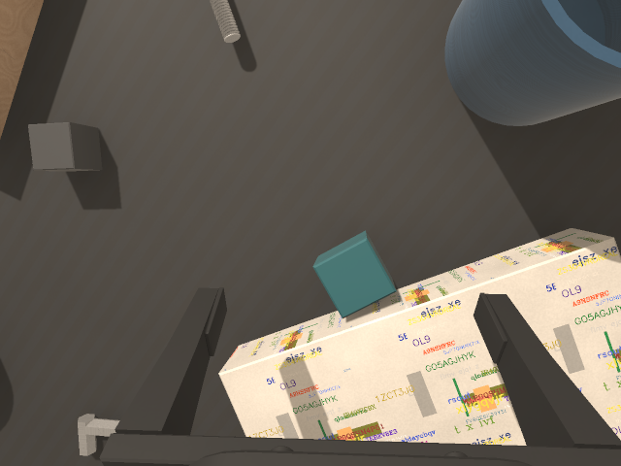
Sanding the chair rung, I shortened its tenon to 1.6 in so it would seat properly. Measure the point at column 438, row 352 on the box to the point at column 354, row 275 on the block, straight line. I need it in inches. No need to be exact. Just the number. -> 2
